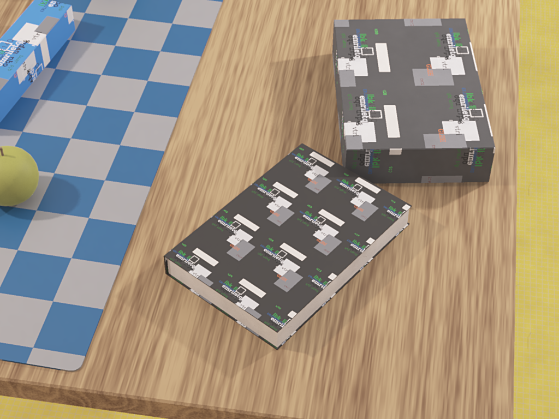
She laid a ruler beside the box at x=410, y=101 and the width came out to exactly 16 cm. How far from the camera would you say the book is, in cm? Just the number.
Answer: 110
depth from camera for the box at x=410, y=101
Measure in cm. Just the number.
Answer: 121.5
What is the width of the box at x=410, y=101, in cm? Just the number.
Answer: 16
